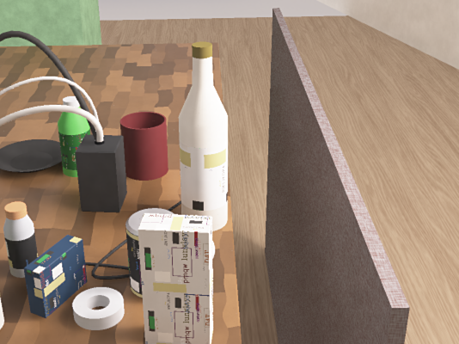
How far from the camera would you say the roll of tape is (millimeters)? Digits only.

883

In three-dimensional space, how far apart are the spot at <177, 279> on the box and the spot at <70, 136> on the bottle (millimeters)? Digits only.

517

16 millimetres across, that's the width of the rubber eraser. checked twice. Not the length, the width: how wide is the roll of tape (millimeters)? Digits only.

67

